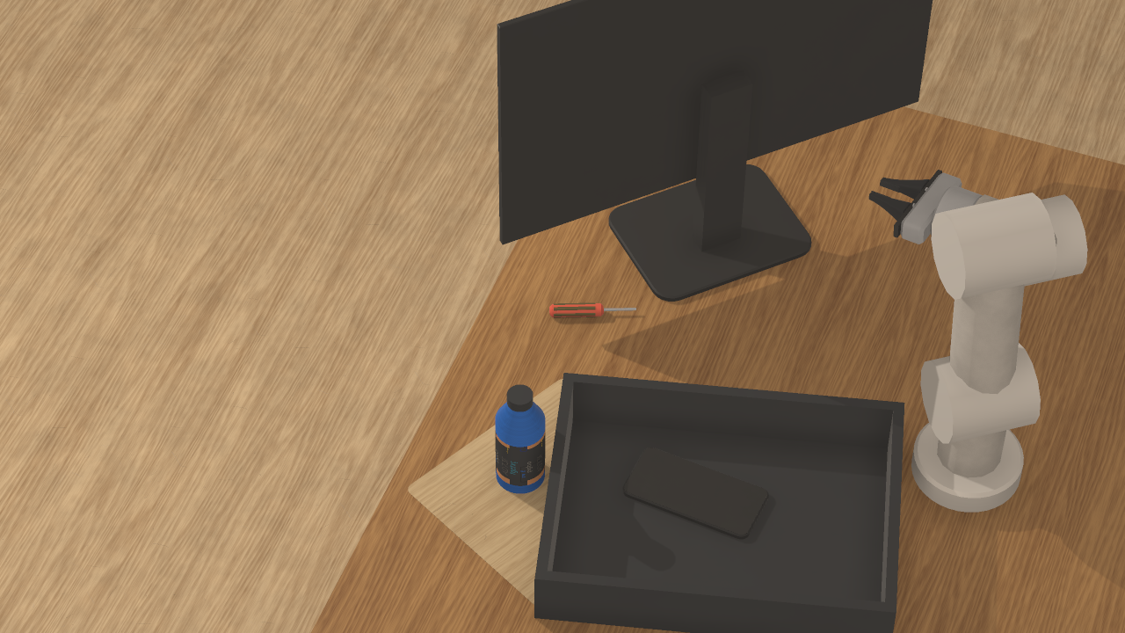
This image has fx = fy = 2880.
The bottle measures 0.06 metres across.
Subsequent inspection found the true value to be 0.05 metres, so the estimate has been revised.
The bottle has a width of 0.05 metres.
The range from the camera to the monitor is 3.12 metres.
